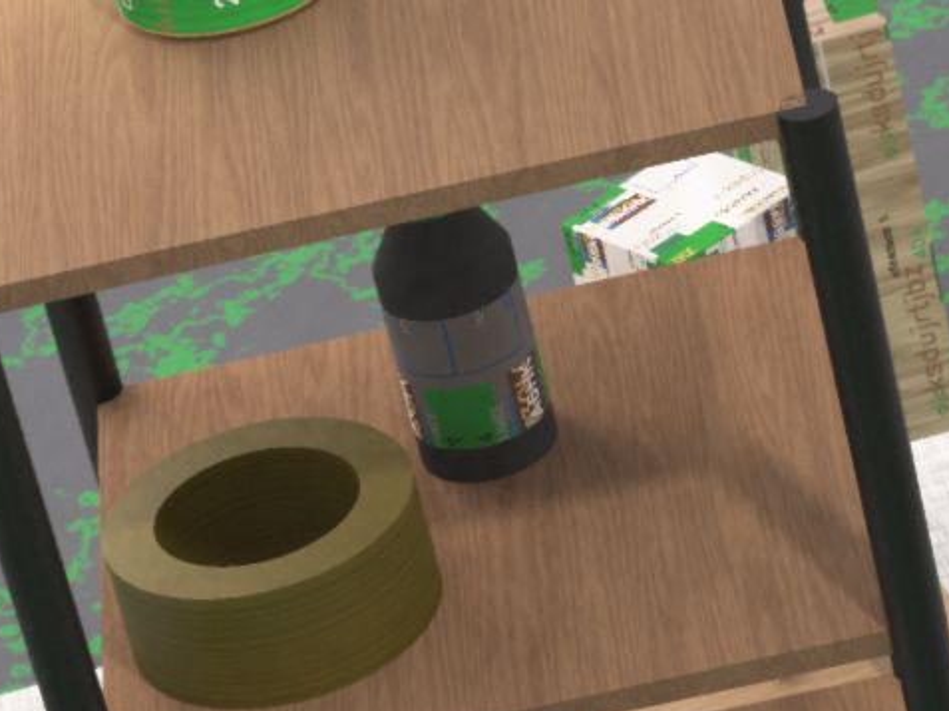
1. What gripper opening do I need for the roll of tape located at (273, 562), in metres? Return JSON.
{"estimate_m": 0.11}
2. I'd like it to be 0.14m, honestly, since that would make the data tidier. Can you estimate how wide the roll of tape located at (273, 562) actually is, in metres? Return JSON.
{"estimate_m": 0.11}
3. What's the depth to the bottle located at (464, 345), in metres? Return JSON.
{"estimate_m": 2.12}
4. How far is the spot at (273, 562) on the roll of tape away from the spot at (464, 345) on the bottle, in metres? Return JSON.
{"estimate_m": 0.13}
